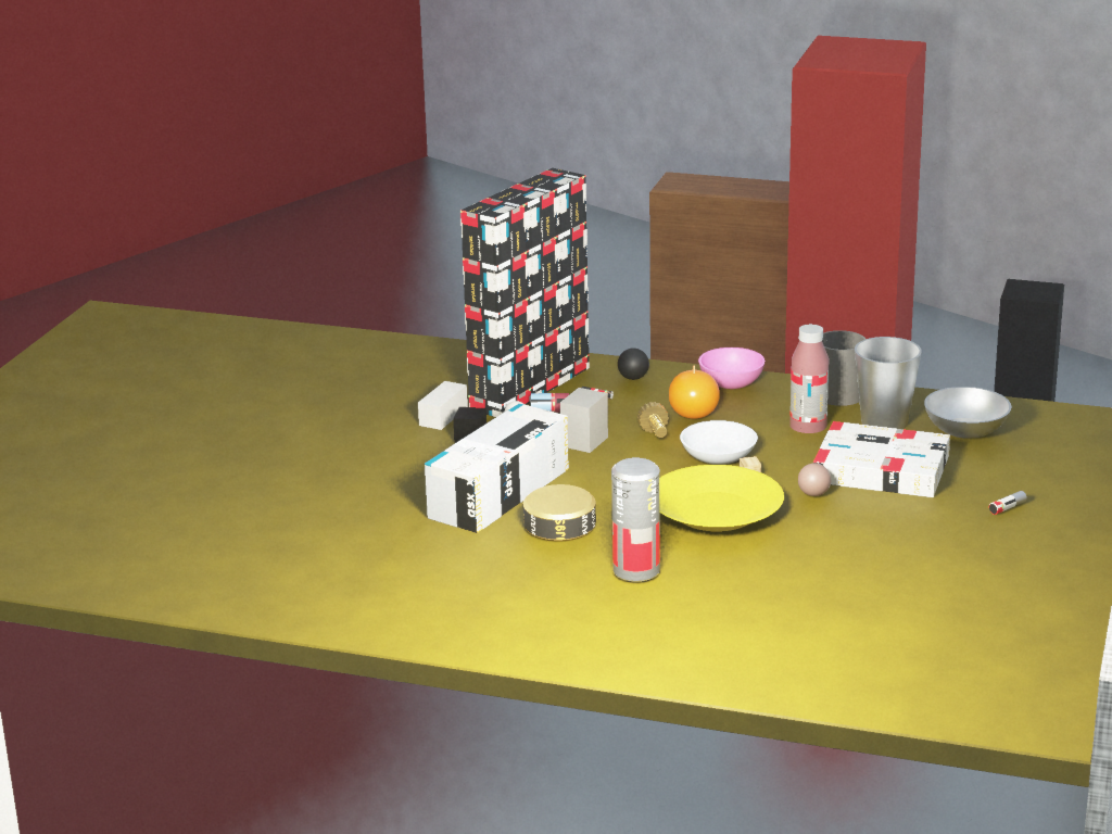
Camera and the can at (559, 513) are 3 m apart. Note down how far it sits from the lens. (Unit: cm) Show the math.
Depth ≈ 300.0 cm, as given
So the depth is 300.0 cm.
